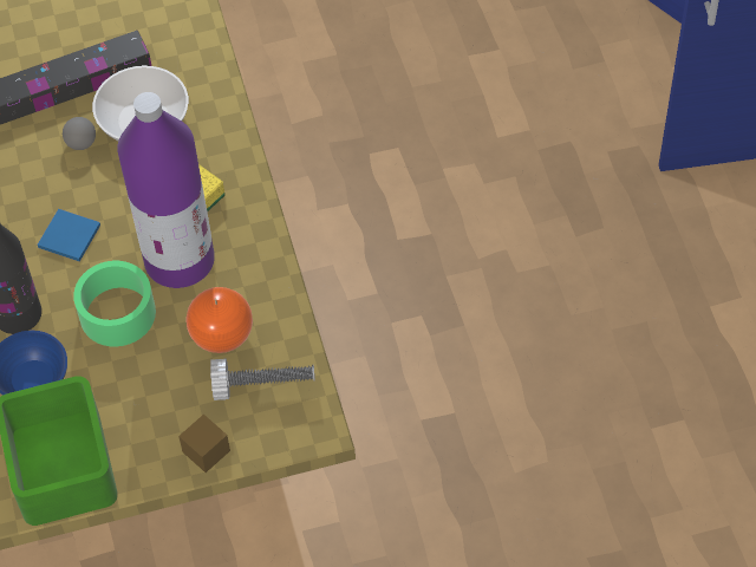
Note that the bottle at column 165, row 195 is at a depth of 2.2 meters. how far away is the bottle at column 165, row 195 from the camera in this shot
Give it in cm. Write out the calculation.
Distance ~ 220.0 cm (given)
So the depth is 220.0 cm.
